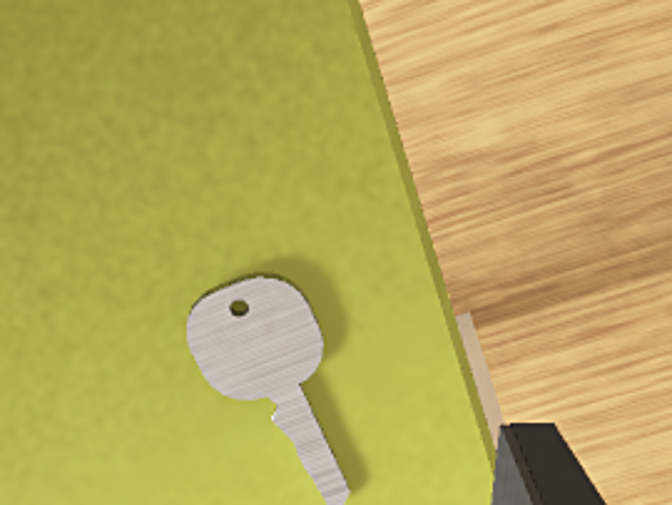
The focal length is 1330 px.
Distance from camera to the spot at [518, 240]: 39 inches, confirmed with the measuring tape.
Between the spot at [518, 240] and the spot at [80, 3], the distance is 31.7 inches.
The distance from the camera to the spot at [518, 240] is 39 inches.
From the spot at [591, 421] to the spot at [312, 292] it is 33.9 inches.
